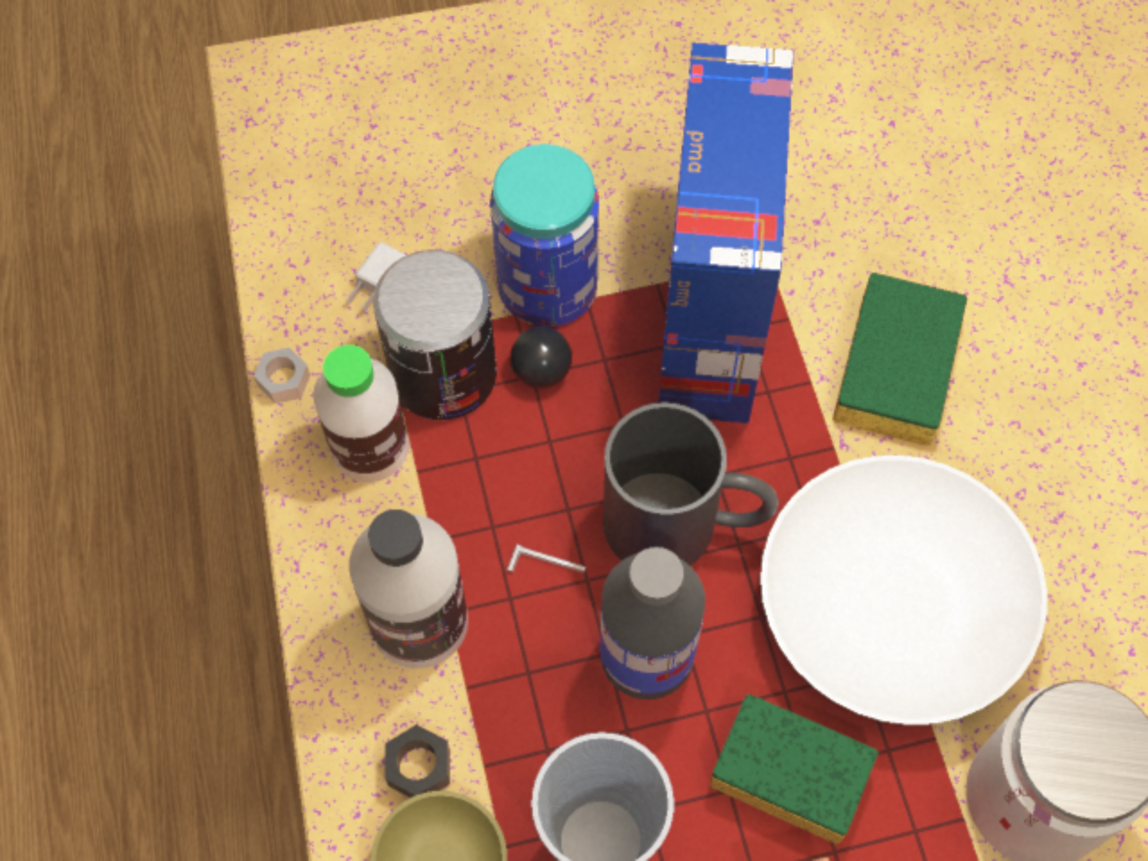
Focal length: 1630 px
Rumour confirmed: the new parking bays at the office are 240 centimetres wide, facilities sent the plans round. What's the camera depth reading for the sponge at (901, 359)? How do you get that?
Physical span ~ 6.9 cm
Edge pixels: (850, 346), (951, 372)
Apparent span = sqrt((951 - 850)**2 + (372 - 346)**2) = 104 px
Distance from the camera = focal length * physical span / apparent span = 1630 * 6.9 / 104 = 108.1 cm
